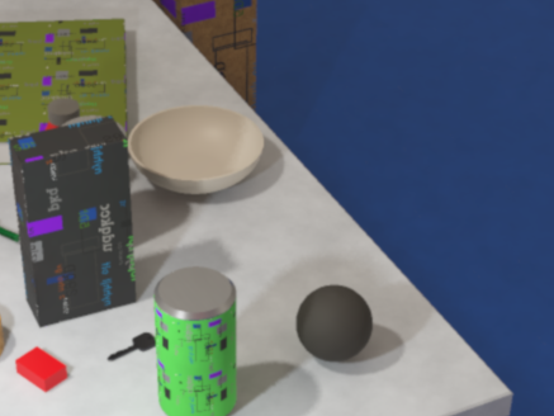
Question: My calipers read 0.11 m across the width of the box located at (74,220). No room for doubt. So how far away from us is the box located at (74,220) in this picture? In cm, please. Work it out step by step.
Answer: Real size ≈ 11.0 cm (from the question)
Edge pixels: (18, 227), (131, 215)
Apparent size = √((131 - 18)² + (227 - 215)²) = 114 px
Focal length ≈ 1490 px
Distance from the camera = focal length · real size / apparent size = 1490 · 11.0 / 114 = 143.8 cm
